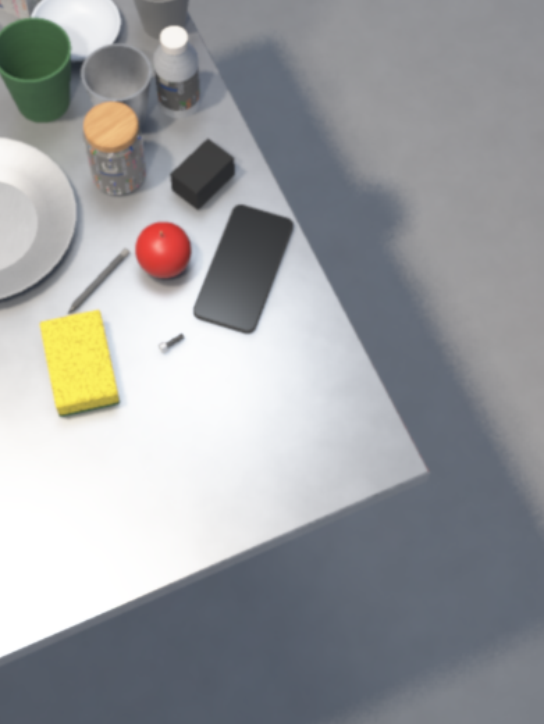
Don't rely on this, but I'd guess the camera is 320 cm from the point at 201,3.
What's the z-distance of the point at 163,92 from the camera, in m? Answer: Approximately 1.6 m.
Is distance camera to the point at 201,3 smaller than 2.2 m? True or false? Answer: False.
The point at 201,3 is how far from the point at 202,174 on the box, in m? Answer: Approximately 1.42 m.
